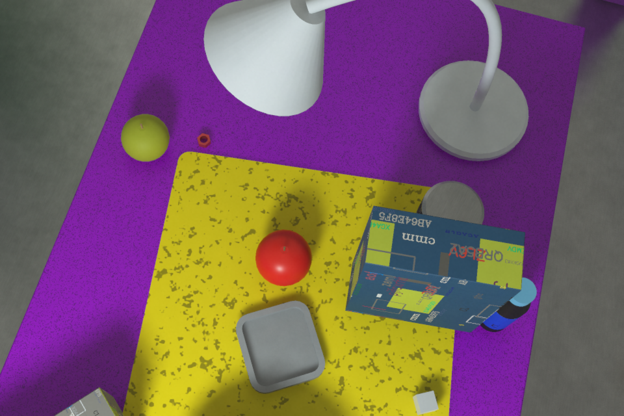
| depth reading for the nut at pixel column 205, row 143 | 103 centimeters |
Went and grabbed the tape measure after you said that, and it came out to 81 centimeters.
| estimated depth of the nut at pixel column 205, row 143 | 81 centimeters |
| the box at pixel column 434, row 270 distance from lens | 61 centimeters |
